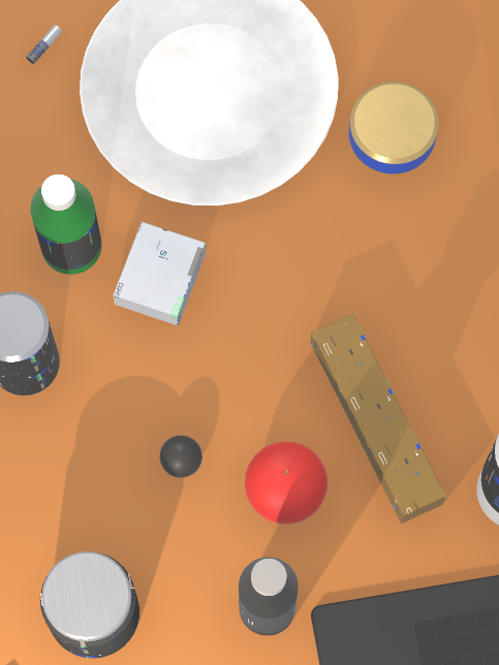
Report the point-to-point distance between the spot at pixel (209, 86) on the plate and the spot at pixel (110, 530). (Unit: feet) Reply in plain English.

Approximately 1.5 ft.

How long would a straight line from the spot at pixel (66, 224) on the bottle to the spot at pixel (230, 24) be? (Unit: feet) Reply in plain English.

Somewhere around 1 ft.

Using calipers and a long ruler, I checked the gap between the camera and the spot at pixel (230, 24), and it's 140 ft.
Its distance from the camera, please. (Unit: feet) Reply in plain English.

About 6.9 ft, going by the photo. Is 140 ft a typo?

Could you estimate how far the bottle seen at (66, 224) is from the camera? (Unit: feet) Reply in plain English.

6.3 ft.

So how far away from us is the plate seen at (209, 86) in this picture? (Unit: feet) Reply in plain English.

It's 6.8 ft away.

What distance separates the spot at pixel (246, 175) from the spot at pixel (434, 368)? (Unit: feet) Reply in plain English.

Straight line: 0.9 ft.

